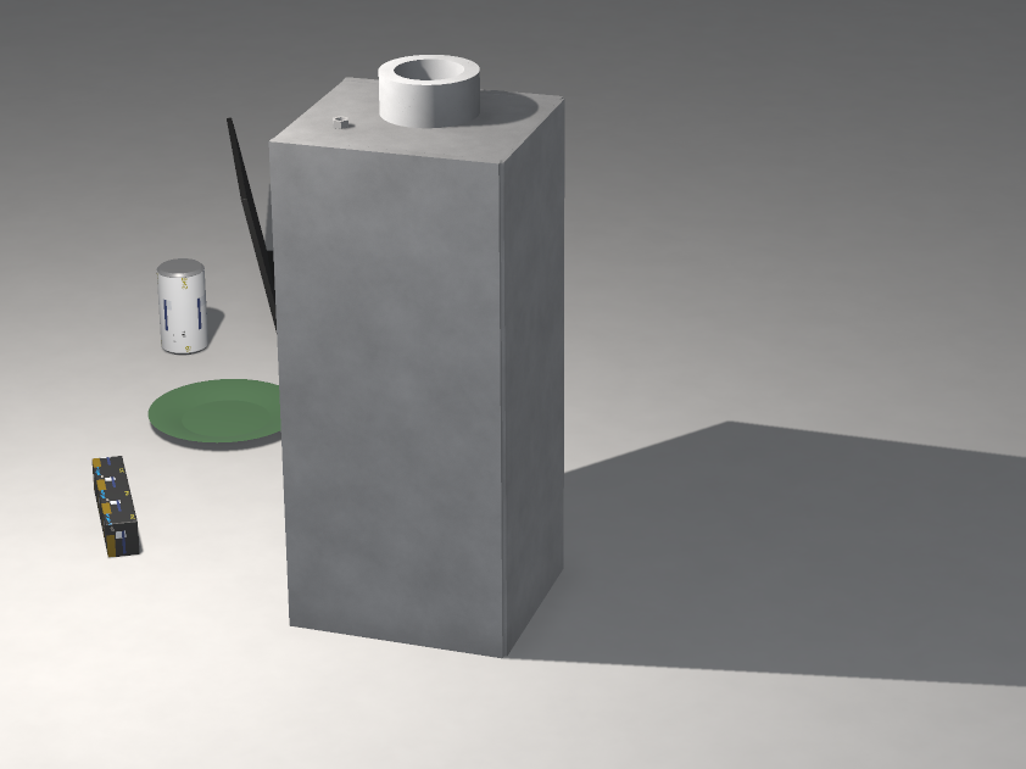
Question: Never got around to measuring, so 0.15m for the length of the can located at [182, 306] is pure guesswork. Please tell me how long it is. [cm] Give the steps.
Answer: Distance ≈ 387.2 cm
Edge pixels: (180, 258), (185, 353)
Apparent span = √((185 − 180)² + (353 − 258)²) = 95 px
Focal length ≈ 2790 px
Actual span = distance × apparent span ÷ focal length = 387.2 × 95 ÷ 2790 = 13.2 cm
